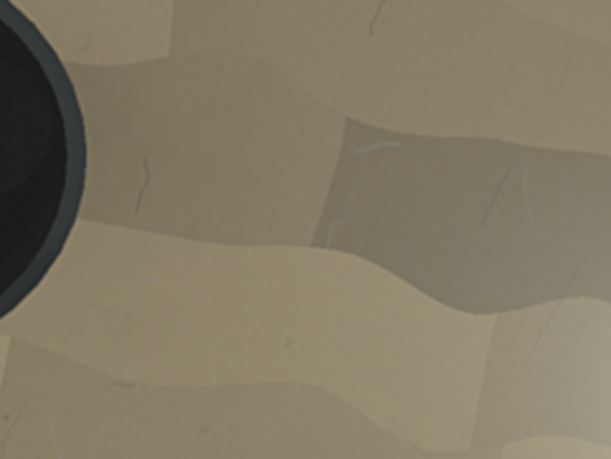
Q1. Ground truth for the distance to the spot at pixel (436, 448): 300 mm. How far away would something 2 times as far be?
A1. 600 mm

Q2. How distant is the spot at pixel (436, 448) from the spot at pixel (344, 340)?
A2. 51 mm

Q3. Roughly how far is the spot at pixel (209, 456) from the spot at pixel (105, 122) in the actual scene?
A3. 107 mm

